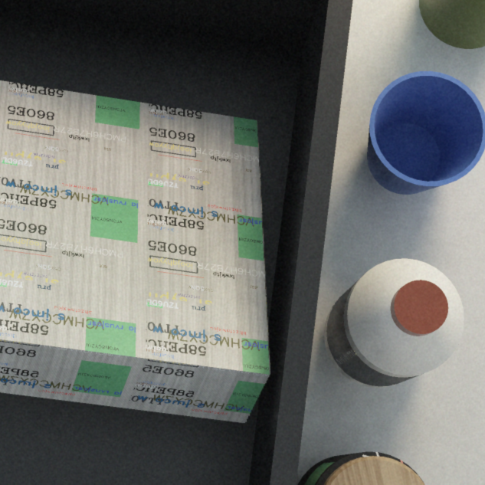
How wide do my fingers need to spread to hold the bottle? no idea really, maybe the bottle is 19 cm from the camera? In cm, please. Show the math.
Distance from the camera ≈ 89.6 cm
Endpoints: (370, 269), (415, 376)
Size in pixels = √((415 − 370)² + (376 − 269)²) = 116 px
Focal length ≈ 1540 px
True size = distance from the camera × size in pixels / focal length = 89.6 × 116 / 1540 = 6.7 cm
